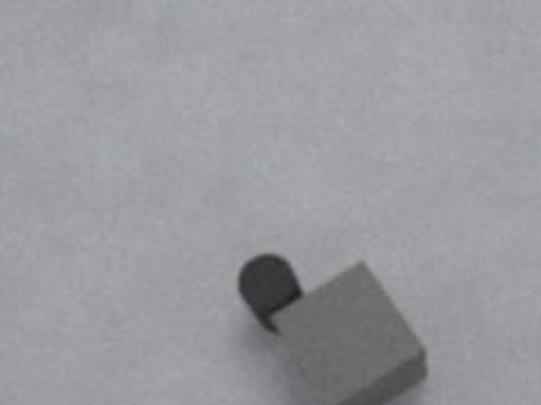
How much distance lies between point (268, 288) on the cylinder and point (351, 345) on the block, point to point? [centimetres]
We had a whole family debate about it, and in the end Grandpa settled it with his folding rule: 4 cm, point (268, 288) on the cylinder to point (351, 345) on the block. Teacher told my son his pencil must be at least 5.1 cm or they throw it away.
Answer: 4 cm
